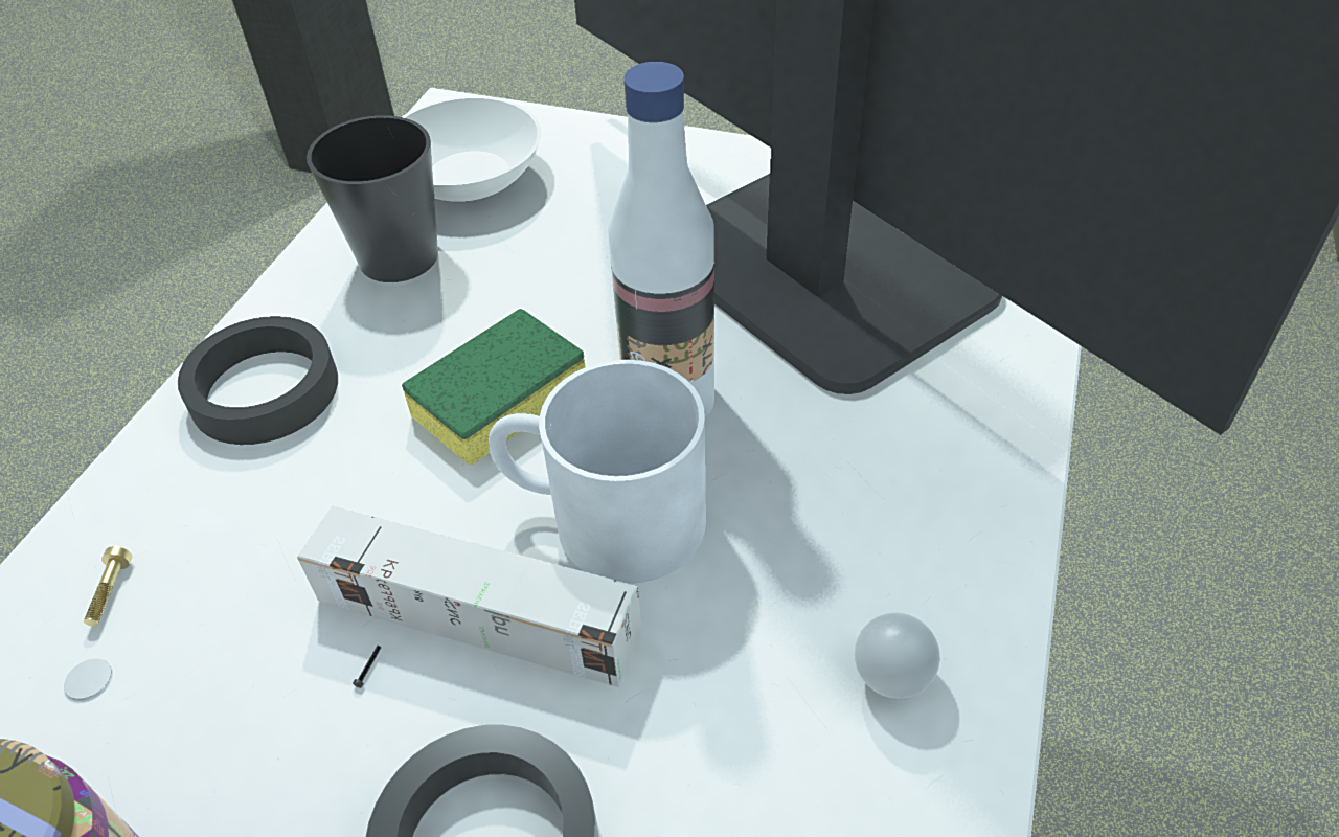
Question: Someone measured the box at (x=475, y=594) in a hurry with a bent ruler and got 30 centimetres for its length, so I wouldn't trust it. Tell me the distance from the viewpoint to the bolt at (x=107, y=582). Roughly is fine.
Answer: The bolt at (x=107, y=582) sits about 61 centimetres away.

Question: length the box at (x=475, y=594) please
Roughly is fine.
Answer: I make the box at (x=475, y=594) about 19 centimetres.

